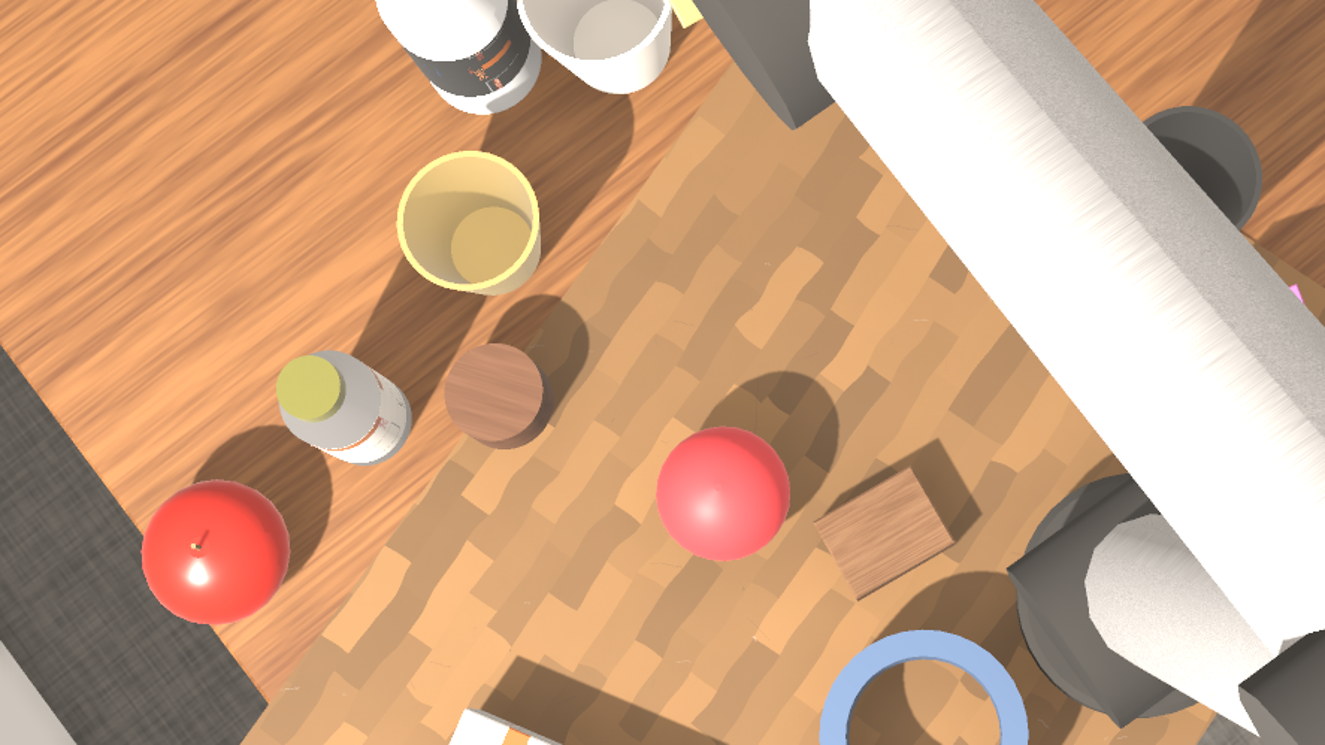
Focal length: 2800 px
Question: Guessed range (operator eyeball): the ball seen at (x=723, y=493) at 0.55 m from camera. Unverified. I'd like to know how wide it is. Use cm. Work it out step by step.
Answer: Depth ≈ 137.8 cm
Opposite edges: (656, 494), (789, 494)
Span in pixels = 789 - 656 = 133 px
Physical span = depth × span in pixels / focal length = 137.8 × 133 / 2800 = 6.5 cm
